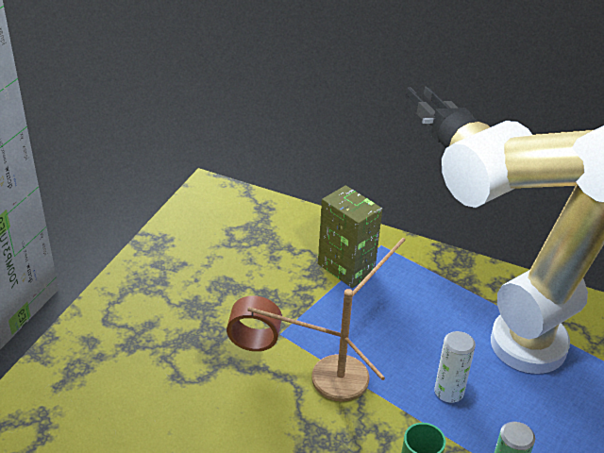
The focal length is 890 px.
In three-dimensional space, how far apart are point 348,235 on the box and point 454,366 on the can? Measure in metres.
Roughly 0.35 m.
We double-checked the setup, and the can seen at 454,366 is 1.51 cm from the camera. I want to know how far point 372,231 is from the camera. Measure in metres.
Looks like 1.73 m.
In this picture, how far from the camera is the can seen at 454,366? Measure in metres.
Roughly 1.51 m. The 1.51 cm figure must have the wrong number or unit.
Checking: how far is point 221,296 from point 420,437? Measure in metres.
approx 0.51 m
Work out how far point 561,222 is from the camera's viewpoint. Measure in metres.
1.45 m.
